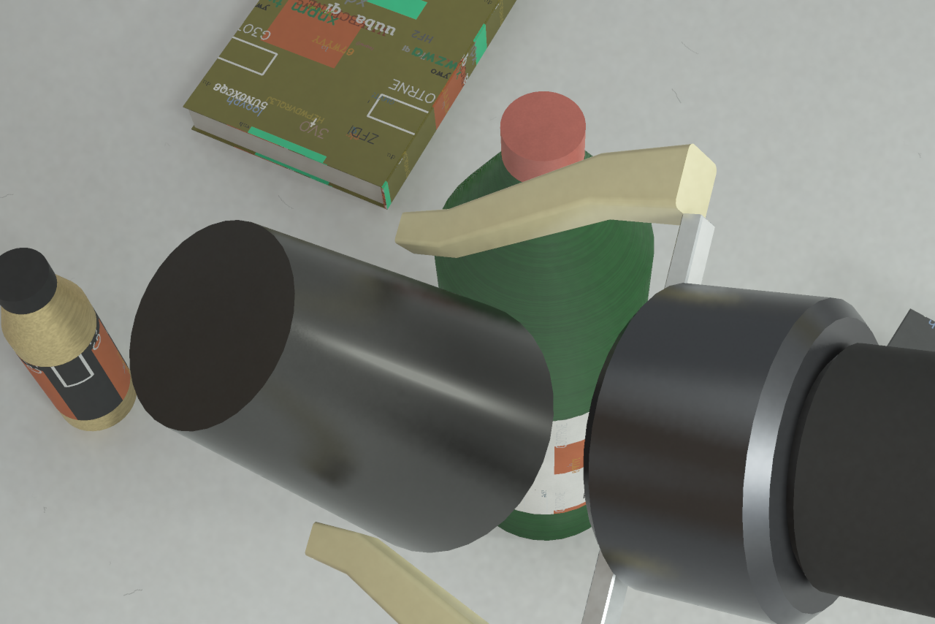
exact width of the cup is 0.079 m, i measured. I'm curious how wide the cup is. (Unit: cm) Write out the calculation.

True size ≈ 7.9 cm (as stated)
So the width is 7.9 cm.
